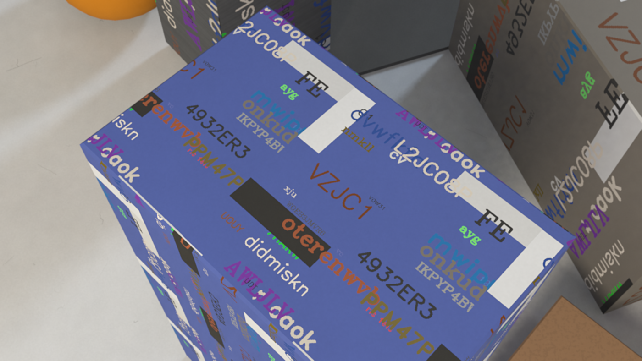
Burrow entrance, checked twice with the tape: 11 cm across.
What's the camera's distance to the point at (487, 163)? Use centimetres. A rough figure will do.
39 cm
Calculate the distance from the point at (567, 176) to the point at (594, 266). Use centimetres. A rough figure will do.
4 cm
